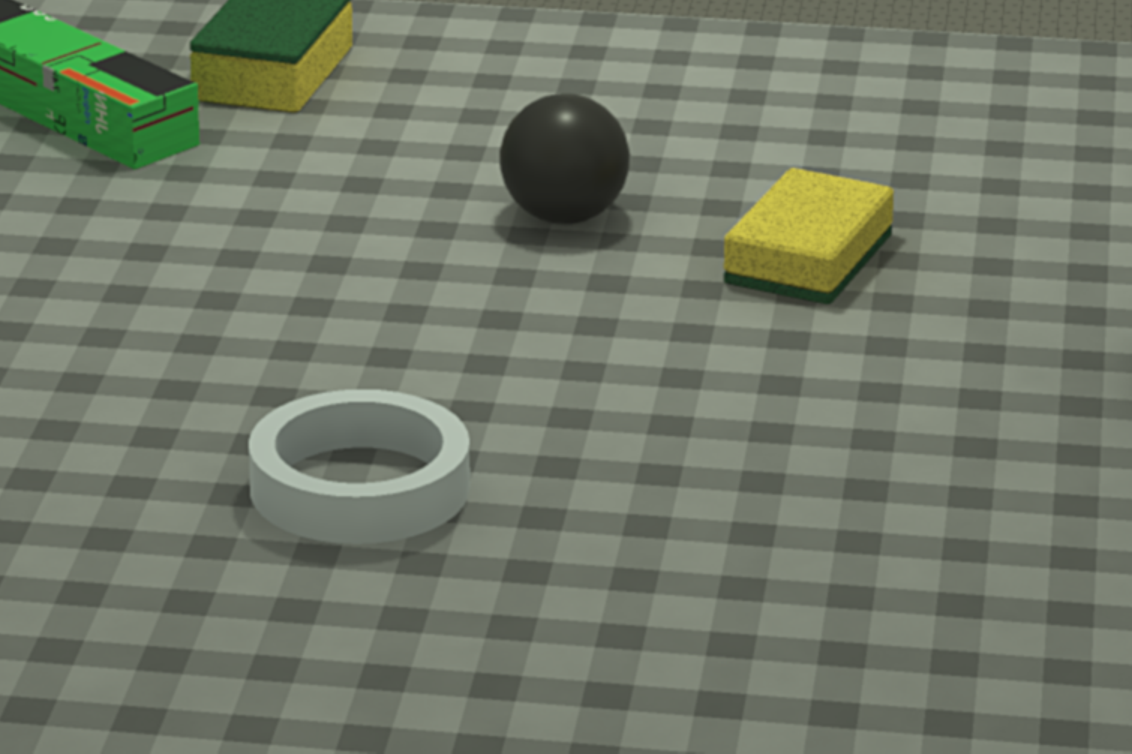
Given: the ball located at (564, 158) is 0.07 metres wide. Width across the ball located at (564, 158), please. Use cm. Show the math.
True span ≈ 7.0 cm (from the question)
No estimate is needed, so the answer is 7.0 cm.
